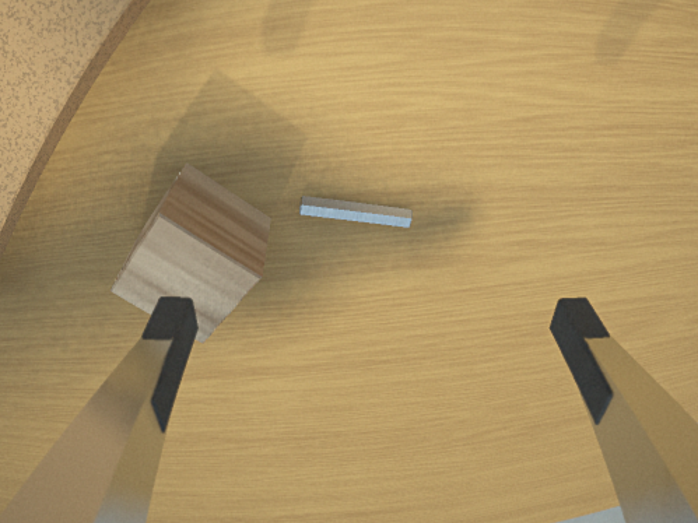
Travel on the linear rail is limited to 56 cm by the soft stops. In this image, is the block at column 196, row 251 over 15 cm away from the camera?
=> no
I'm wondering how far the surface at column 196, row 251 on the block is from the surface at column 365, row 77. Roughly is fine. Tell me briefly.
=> Estimated: 7 cm.
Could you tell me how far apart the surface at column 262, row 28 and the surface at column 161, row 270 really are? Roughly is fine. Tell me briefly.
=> The distance is about 7 cm.
